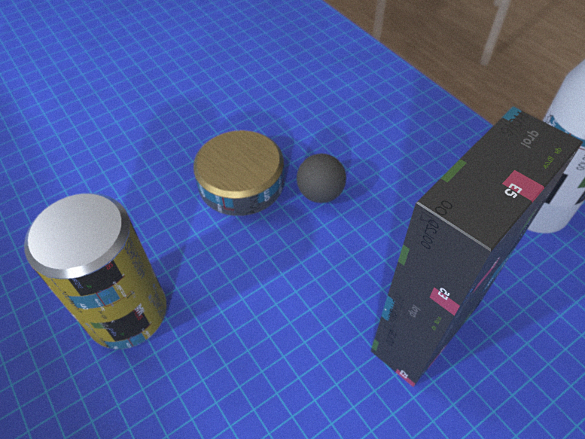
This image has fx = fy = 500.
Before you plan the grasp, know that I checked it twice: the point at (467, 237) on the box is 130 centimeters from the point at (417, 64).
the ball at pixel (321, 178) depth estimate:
35.6 centimeters.
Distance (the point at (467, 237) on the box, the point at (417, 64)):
130 centimeters.
